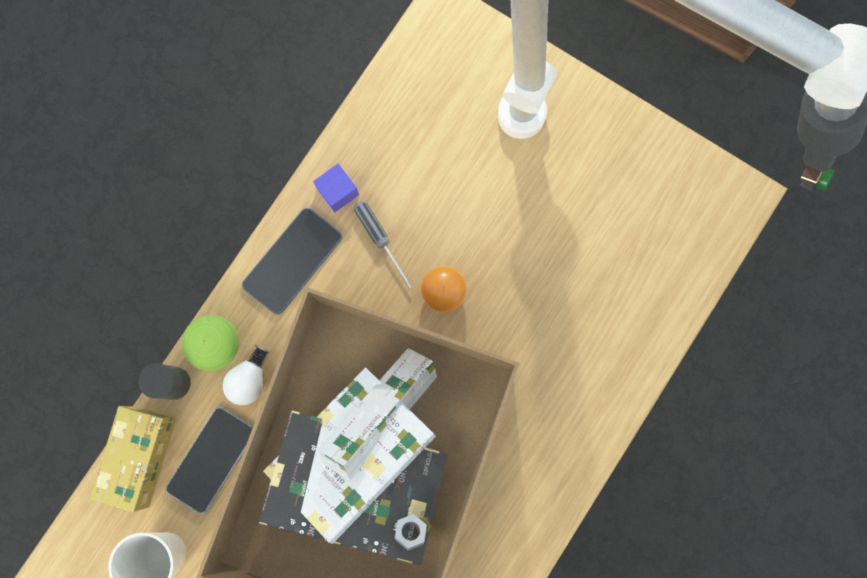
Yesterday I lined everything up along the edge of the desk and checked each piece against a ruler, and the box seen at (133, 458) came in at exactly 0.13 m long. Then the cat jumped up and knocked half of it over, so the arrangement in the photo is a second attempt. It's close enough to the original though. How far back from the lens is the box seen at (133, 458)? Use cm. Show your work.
Actual size ≈ 13.0 cm (from the question)
Endpoints: (118, 507), (147, 410)
Size in pixels = √((147 − 118)² + (507 − 410)²) = 101 px
Focal length ≈ 940 px
Distance from the camera = focal length × actual size ÷ size in pixels = 940 × 13.0 ÷ 101 = 121.0 cm
